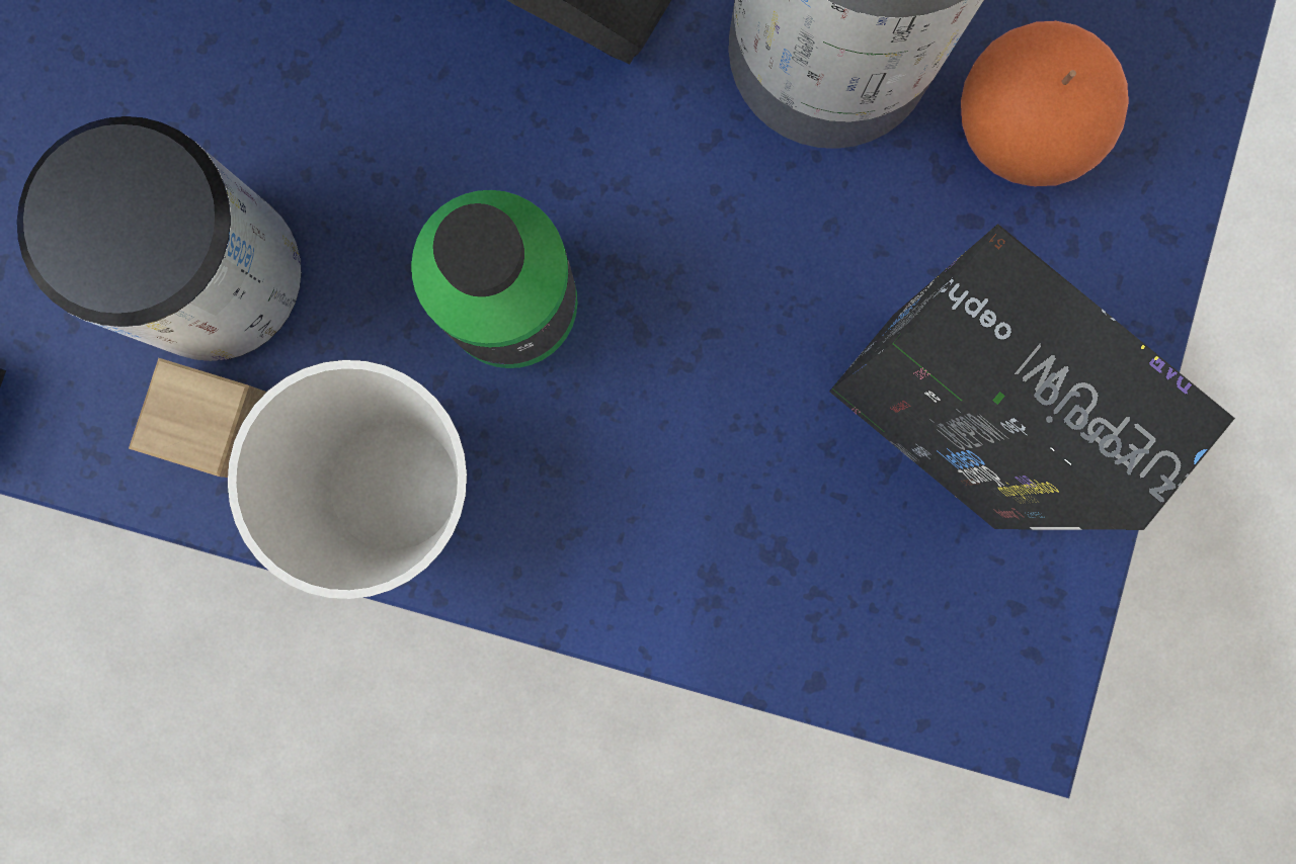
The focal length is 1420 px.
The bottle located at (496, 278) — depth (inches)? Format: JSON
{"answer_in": 18.9}
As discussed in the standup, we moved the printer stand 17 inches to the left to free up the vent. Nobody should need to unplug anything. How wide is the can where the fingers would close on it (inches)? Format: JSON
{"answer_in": 2.7}
